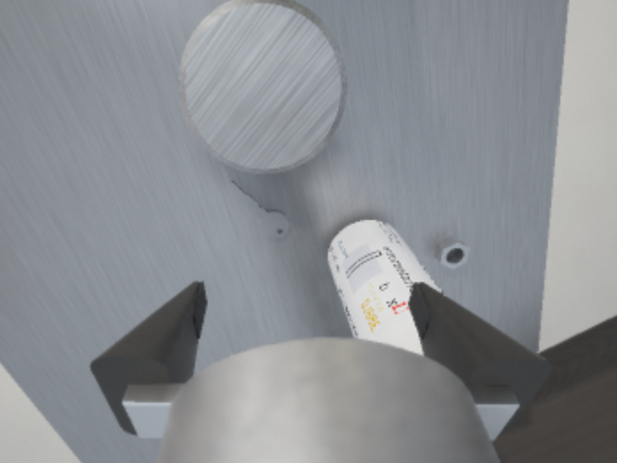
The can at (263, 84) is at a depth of 0.18 meters.
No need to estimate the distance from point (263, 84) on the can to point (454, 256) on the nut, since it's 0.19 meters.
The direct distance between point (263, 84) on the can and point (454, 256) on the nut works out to 0.19 meters.
